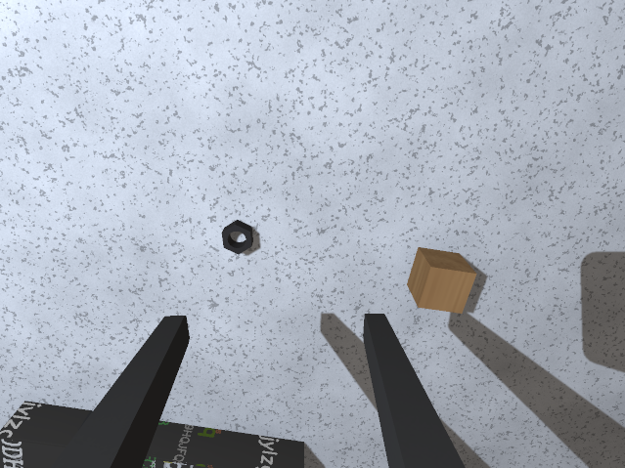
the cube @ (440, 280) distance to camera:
21.7 cm.
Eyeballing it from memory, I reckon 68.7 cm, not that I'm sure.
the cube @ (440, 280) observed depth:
21.7 cm.
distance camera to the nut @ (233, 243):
23 cm.
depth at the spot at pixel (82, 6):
18.6 cm.
